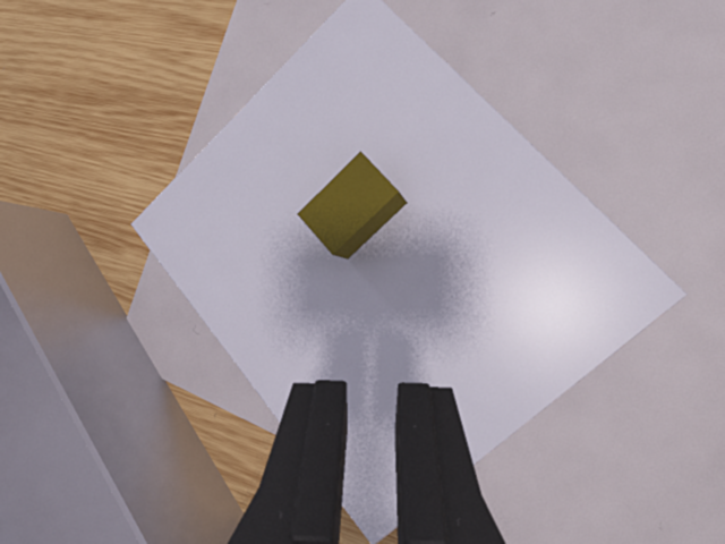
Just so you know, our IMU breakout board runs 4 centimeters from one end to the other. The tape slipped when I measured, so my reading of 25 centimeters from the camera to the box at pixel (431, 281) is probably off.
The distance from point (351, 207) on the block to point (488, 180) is 6 centimeters.
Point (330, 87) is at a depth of 22 centimeters.
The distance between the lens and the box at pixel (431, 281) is 20 centimeters.
